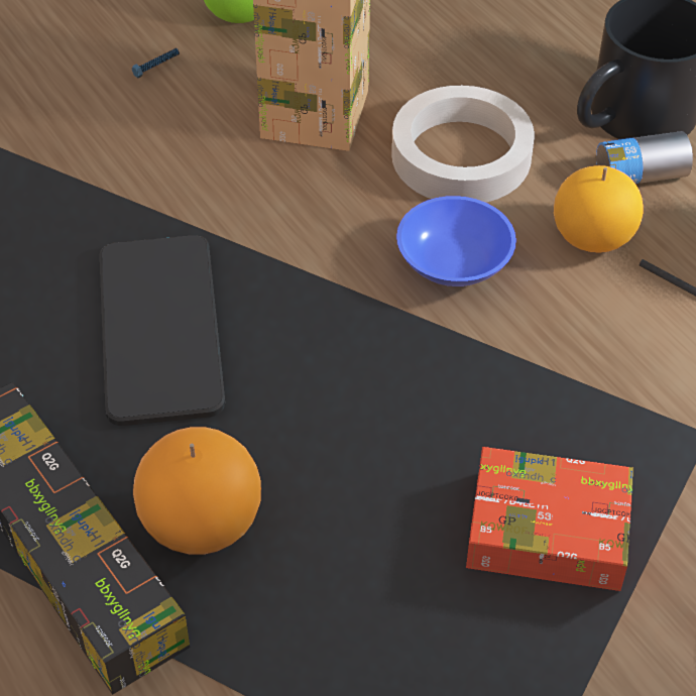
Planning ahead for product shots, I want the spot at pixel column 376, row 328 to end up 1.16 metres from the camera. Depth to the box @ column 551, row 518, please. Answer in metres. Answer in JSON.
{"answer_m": 0.88}

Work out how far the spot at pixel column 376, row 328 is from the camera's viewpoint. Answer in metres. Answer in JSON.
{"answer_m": 1.01}

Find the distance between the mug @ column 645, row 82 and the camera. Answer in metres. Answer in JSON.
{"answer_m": 1.08}

